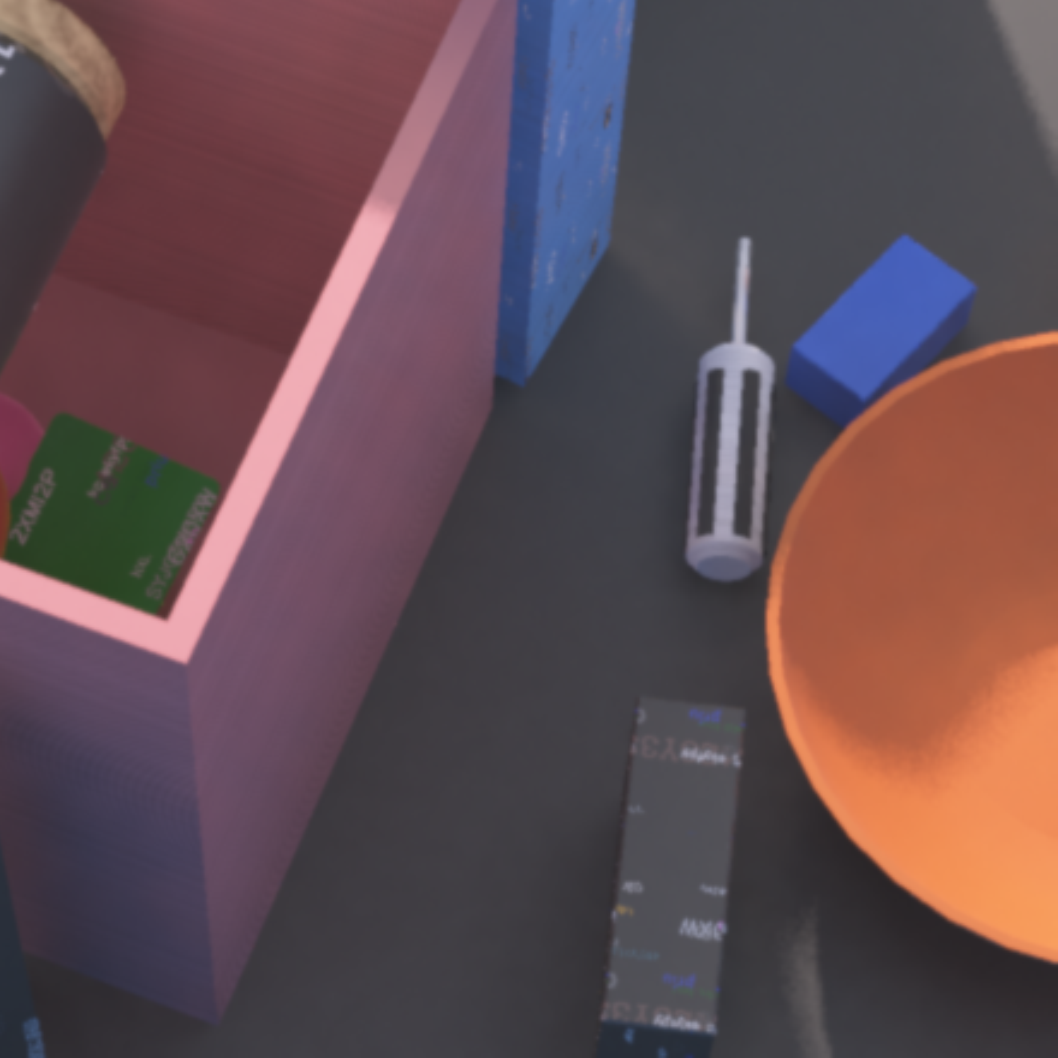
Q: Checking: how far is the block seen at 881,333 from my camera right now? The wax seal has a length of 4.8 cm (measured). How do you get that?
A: Physical size ≈ 5.5 cm
Edge pixels: (811, 403), (947, 267)
Size in the image = √((947 − 811)² + (403 − 267)²) = 192 px
Focal length ≈ 3900 px
Depth = focal length × physical size ÷ size in the image = 3900 × 5.5 ÷ 192 = 111.7 cm
